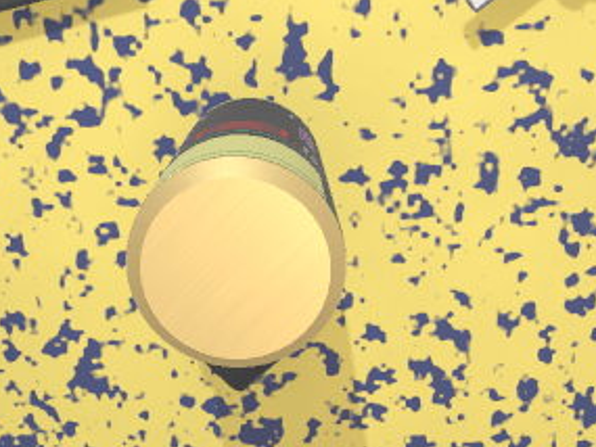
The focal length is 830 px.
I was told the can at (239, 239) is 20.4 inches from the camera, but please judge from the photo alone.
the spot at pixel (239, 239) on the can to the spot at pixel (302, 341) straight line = 1.2 inches
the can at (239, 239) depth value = 7.6 inches
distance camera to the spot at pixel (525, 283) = 13.4 inches
